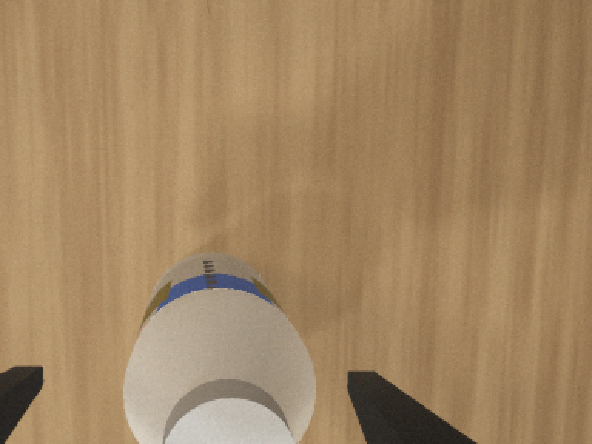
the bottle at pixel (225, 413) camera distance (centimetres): 13.7
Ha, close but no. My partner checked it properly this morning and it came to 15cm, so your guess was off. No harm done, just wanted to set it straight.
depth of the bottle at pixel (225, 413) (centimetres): 15
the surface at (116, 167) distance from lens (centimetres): 30.1
